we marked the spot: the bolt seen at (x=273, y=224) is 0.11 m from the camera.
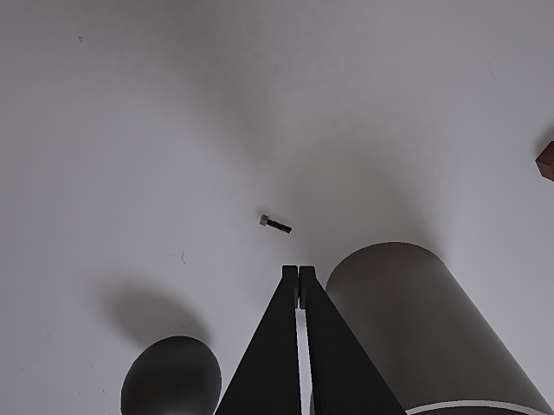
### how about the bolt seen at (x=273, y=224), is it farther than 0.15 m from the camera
no

